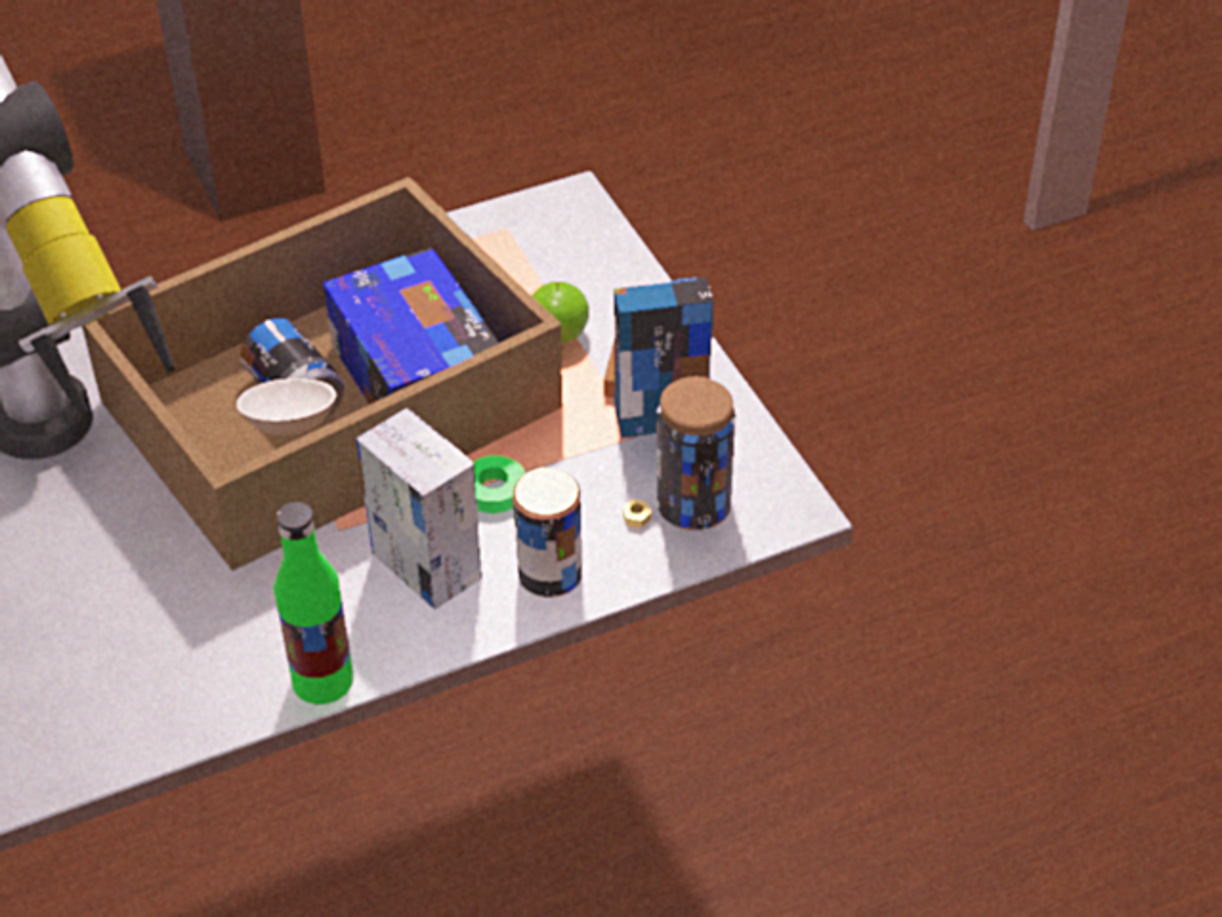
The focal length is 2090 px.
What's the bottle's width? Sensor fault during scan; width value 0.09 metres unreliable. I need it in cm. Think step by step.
Depth ~ 187.8 cm
Edges: (276, 609), (340, 597)
Span in the image = sqrt((340 - 276)**2 + (609 - 597)**2) = 65 px
Actual span = depth * span in the image / focal length = 187.8 * 65 / 2090 = 5.8 cm
